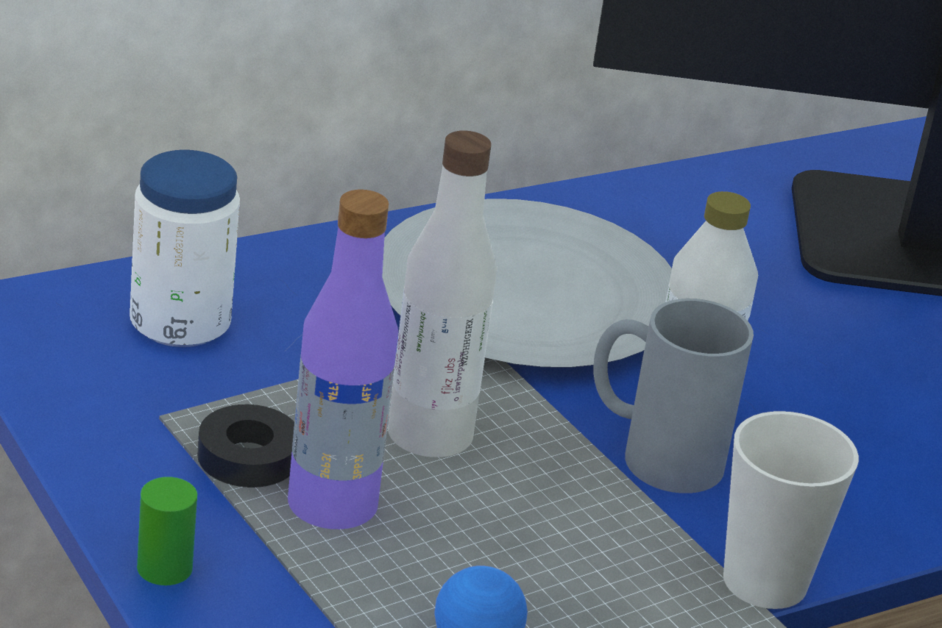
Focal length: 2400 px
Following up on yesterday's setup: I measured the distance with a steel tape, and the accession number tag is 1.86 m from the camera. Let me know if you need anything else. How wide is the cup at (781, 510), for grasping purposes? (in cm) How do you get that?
Depth ≈ 151.3 cm
Opposite edges: (728, 506), (837, 514)
Apparent span = √((837 − 728)² + (514 − 506)²) = 109 px
Actual span = depth × apparent span ÷ focal length = 151.3 × 109 ÷ 2400 = 6.9 cm
